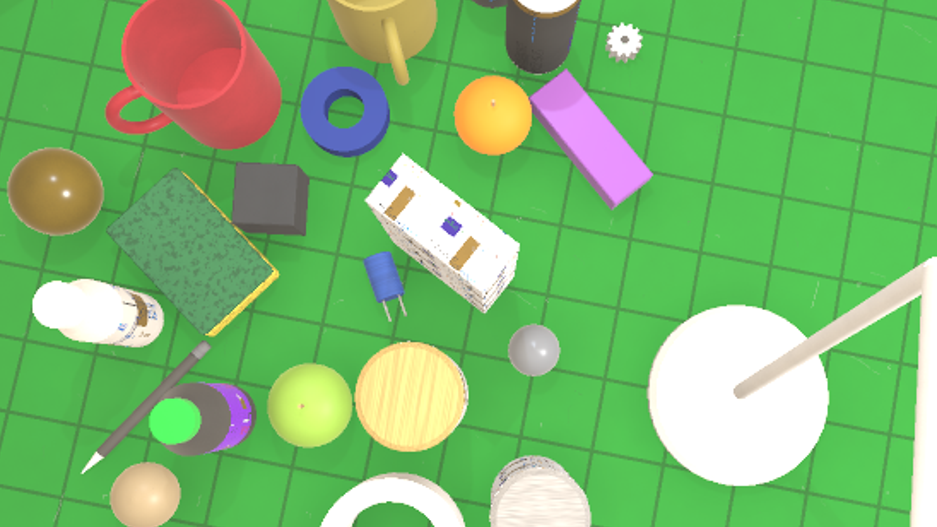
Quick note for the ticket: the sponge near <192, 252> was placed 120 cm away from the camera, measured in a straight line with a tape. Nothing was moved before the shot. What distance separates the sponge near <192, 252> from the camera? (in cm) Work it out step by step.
Distance from the camera = 120.0 cm (from the question)
So the depth is 120.0 cm.
